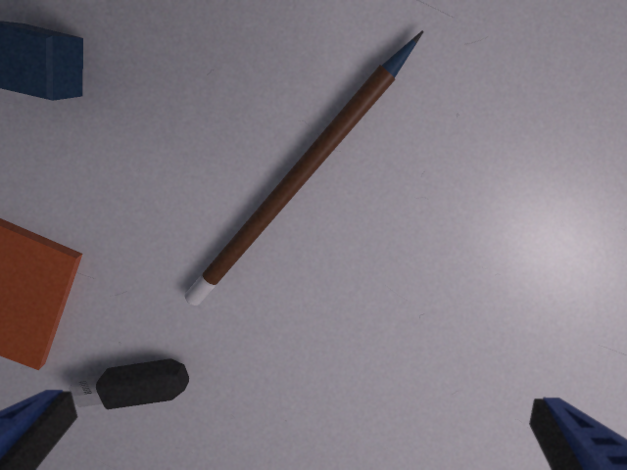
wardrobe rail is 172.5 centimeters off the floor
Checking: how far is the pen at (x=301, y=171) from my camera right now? 17.2 centimeters
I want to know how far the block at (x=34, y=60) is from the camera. 15.2 centimeters
